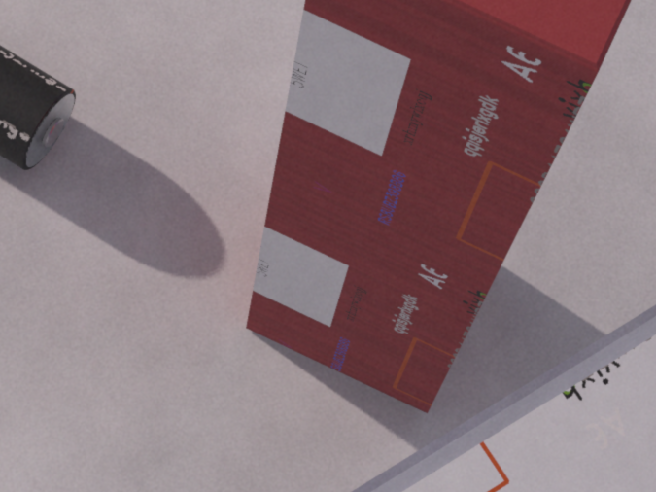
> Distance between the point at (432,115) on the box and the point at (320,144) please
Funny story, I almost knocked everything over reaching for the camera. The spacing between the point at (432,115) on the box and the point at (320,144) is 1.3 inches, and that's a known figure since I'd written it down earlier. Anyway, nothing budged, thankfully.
1.3 inches
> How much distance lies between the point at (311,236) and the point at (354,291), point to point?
0.8 inches
